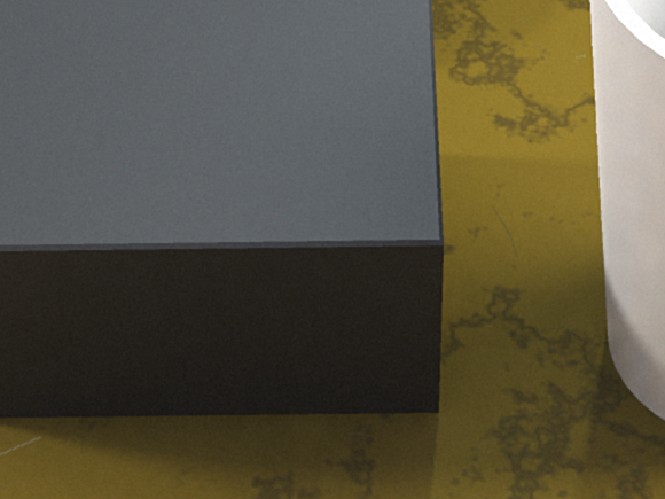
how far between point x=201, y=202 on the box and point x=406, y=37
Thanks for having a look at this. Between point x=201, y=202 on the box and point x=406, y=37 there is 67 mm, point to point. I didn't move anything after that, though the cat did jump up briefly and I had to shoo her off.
67 mm
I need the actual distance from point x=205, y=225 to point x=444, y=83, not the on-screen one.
130 mm
